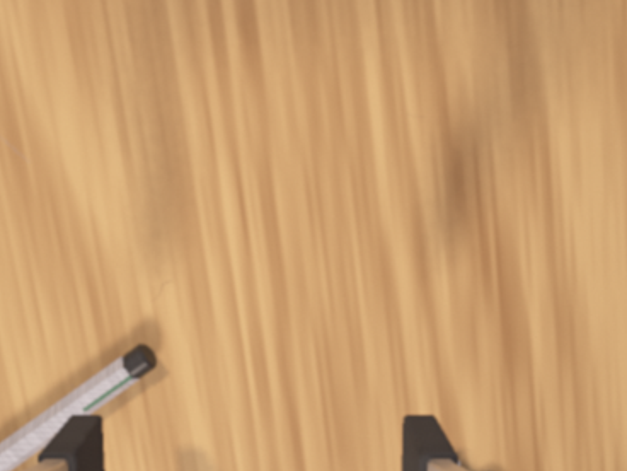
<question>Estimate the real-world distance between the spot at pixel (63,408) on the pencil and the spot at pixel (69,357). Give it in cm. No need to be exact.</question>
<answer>2</answer>
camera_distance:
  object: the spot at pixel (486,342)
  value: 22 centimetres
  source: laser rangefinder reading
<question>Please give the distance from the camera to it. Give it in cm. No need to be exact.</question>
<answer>22</answer>
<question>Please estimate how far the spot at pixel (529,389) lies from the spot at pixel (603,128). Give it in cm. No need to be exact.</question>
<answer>10</answer>
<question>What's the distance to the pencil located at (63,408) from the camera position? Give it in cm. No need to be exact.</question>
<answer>20</answer>
